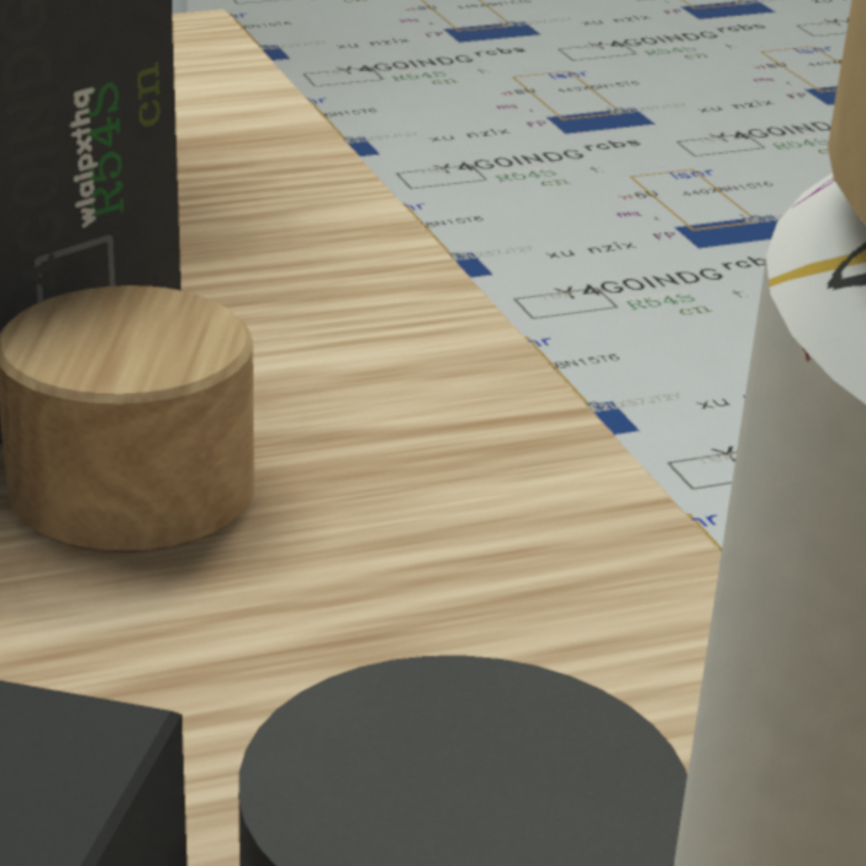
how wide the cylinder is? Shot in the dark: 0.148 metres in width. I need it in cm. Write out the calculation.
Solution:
Depth ~ 28.6 cm
Edge pixels: (1, 420), (253, 417)
Size in pixels = sqrt((253 - 1)**2 + (420 - 417)**2) = 252 px
Focal length ~ 2020 px
True size = depth * size in pixels / focal length = 28.6 * 252 / 2020 = 3.6 cm
